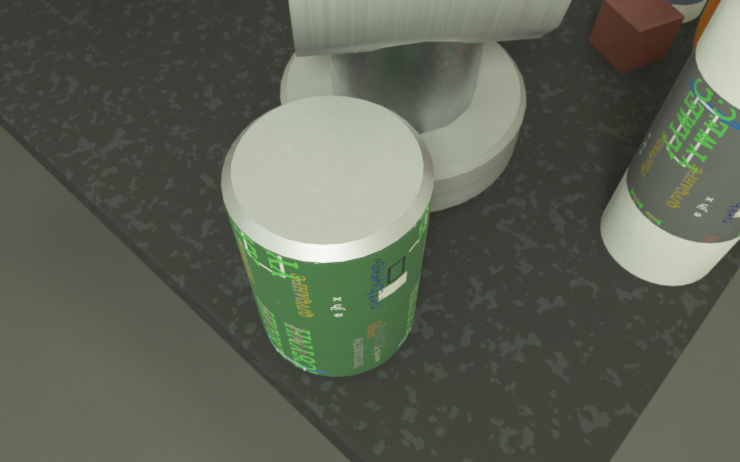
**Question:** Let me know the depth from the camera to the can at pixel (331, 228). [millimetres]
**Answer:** 198

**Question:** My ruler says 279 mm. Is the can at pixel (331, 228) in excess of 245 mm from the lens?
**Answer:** Yes.

